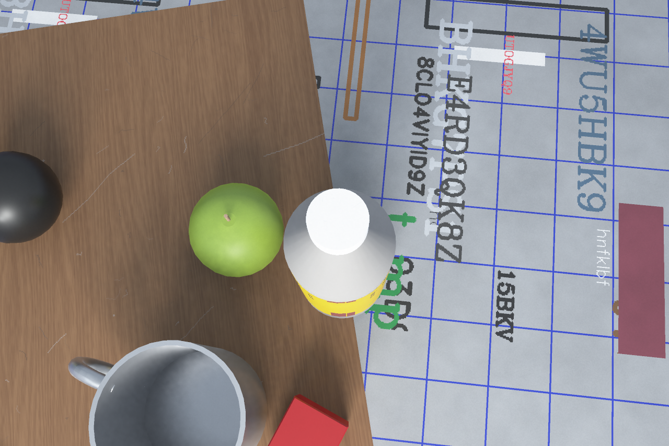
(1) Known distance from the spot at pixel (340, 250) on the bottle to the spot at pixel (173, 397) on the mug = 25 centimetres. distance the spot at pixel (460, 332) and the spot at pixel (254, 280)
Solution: ~18 centimetres
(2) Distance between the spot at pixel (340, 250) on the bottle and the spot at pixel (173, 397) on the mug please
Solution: 25 centimetres
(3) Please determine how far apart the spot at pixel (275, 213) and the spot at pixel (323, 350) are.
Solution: ~12 centimetres
